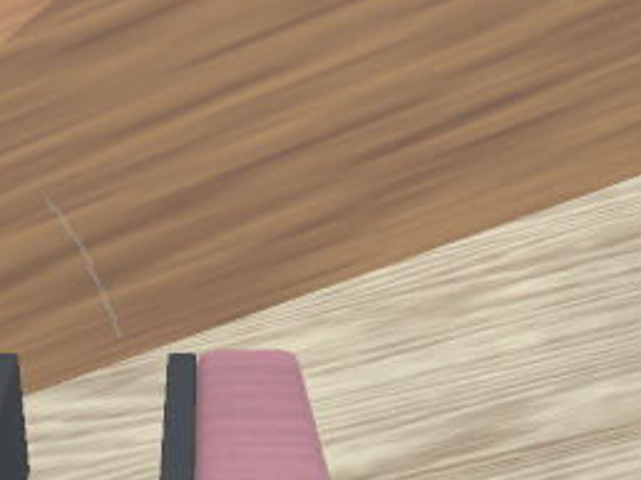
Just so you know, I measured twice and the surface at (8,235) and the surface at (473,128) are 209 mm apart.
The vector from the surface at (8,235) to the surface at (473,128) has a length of 209 mm.
